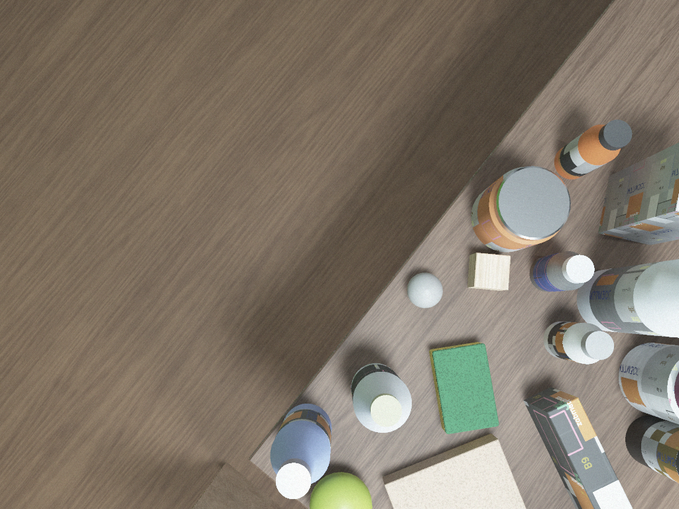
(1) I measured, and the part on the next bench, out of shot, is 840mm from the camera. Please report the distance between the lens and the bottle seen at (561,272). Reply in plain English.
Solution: The z-distance from the camera to the bottle seen at (561,272) is 688mm.
